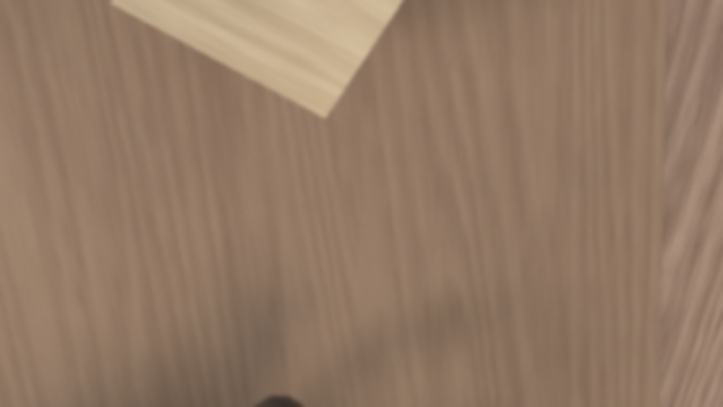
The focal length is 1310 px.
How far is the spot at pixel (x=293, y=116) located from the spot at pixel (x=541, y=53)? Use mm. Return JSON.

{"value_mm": 50}

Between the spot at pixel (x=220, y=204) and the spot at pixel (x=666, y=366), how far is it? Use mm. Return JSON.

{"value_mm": 108}

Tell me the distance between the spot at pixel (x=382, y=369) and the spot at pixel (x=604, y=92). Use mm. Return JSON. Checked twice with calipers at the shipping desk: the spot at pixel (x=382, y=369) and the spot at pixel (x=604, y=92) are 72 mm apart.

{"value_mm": 72}

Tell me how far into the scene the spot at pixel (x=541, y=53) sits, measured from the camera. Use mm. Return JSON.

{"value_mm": 244}

